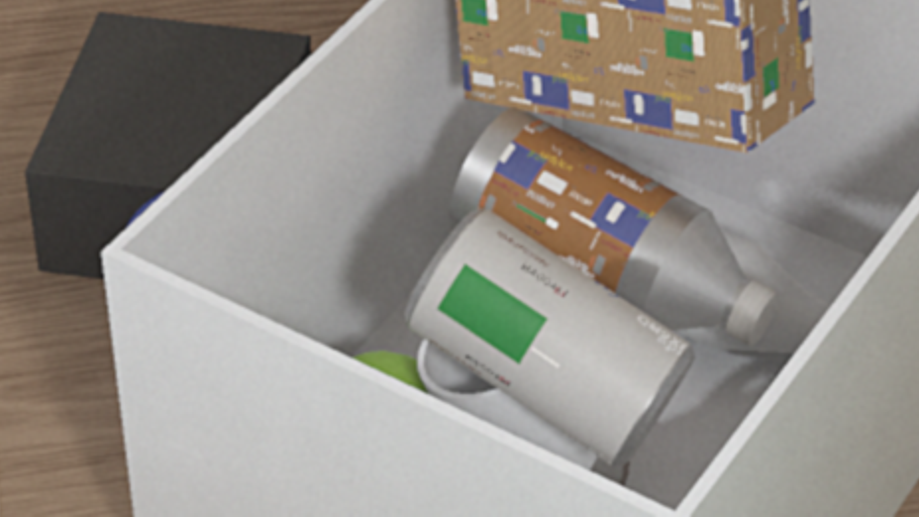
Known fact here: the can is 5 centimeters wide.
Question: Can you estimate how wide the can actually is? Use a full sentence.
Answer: Edge to edge, the can spans 5 centimeters.

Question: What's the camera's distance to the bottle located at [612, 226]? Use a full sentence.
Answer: Measured from the camera, the bottle located at [612, 226] is 106 centimeters away.

